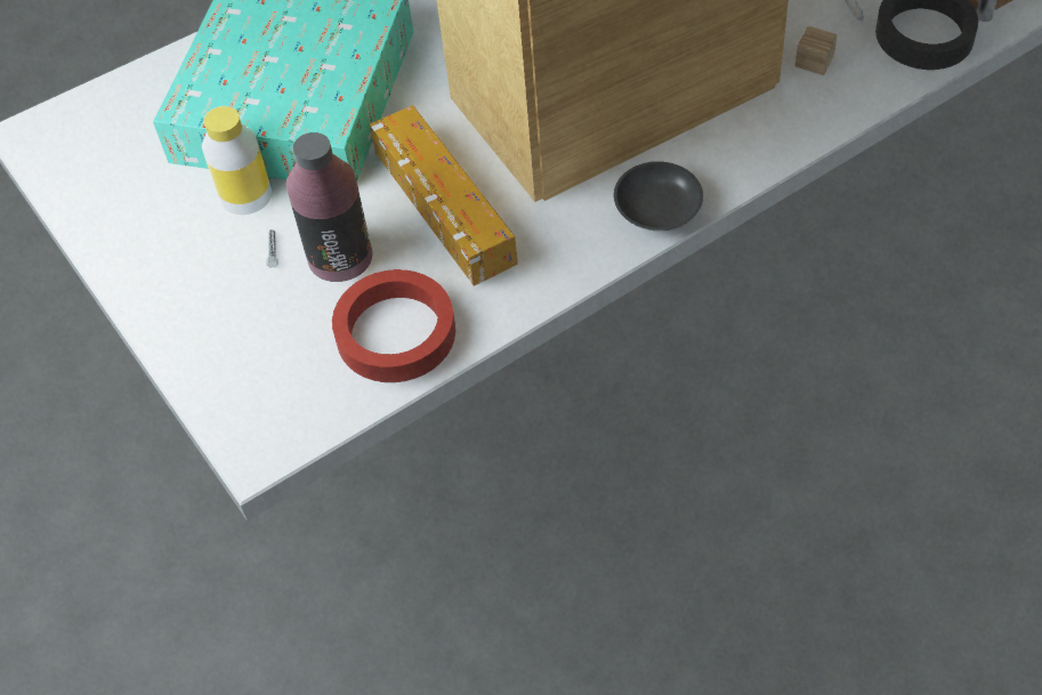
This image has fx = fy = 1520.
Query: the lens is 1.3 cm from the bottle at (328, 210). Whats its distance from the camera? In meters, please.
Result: It looks closer to 1.26 meters, so I'd double-check that 1.3 cm.
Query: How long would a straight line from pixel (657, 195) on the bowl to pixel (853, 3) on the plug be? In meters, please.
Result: Looks like 0.32 meters.
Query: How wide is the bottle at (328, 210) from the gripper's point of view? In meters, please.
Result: It measures about 0.06 meters.
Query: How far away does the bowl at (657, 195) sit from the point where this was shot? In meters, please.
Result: Approximately 1.4 meters.
